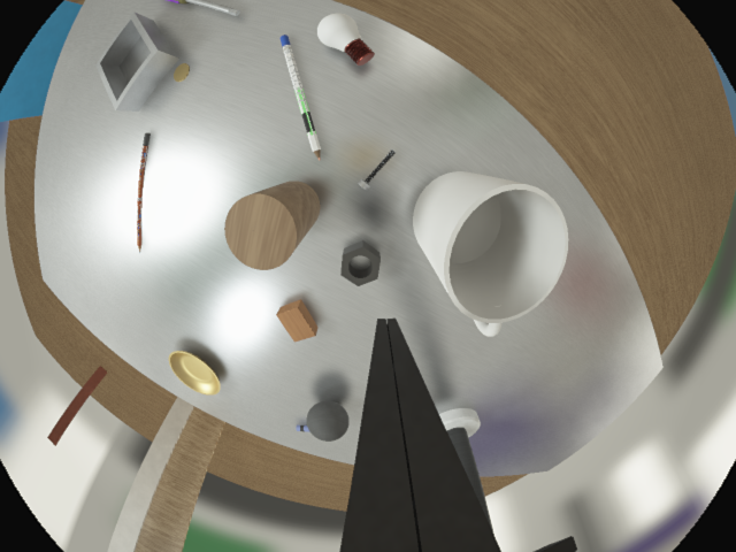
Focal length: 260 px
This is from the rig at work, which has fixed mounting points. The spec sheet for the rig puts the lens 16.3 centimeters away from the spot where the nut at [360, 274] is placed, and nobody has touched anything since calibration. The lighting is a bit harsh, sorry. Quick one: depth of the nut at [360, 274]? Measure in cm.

16.3 centimeters

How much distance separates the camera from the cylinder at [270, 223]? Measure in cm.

9.6 centimeters

